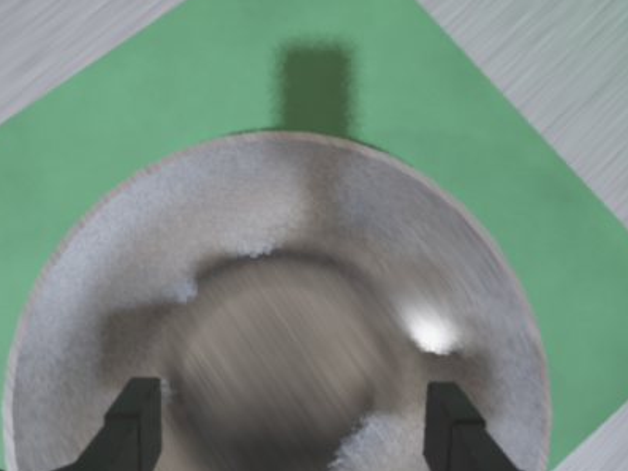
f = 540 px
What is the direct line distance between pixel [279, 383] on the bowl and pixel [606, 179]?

6.5 inches

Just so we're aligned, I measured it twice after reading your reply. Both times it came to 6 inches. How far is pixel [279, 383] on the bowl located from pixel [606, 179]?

6 inches

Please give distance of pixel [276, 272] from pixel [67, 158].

3.7 inches

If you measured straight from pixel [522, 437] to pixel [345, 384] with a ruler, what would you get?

2.3 inches

